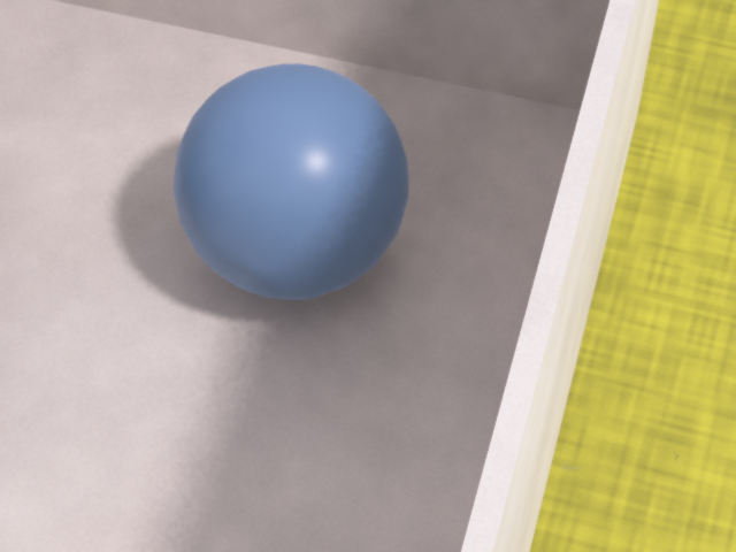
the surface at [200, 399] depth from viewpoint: 55.7 cm.
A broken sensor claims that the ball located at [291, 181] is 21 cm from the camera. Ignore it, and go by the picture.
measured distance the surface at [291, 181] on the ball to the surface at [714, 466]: 14.2 cm.
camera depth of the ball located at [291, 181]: 52.9 cm.
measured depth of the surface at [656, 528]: 53.8 cm.
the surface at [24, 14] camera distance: 64.5 cm.
